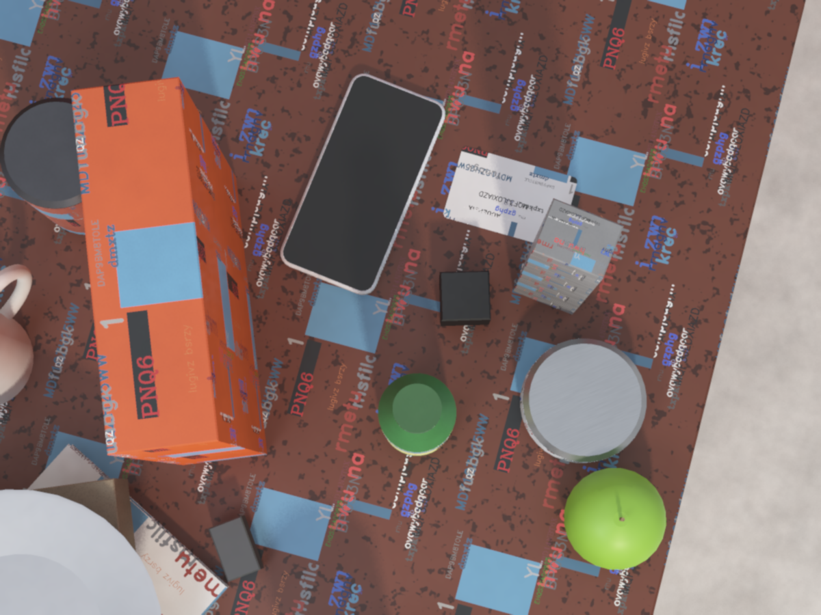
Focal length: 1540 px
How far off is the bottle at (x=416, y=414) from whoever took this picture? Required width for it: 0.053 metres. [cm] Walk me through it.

Actual span ≈ 4.9 cm
Edges: (381, 396), (451, 431)
Span in pixels = sqrt((451 - 381)^2 + (431 - 396)^2) = 78 px
Depth = focal length * actual span / span in pixels = 1540 * 4.9 / 78 = 96.7 cm
